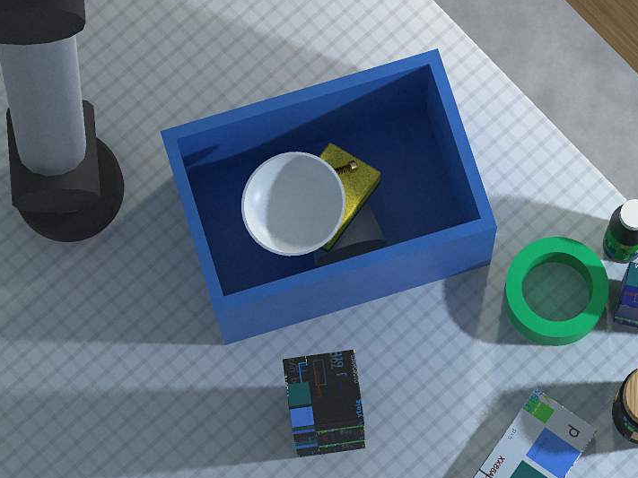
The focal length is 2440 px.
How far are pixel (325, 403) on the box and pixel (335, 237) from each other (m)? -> About 0.21 m
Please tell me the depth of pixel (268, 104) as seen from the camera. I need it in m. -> About 2.52 m
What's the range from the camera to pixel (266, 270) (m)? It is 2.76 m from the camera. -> 2.76 m
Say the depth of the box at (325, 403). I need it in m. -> About 2.52 m
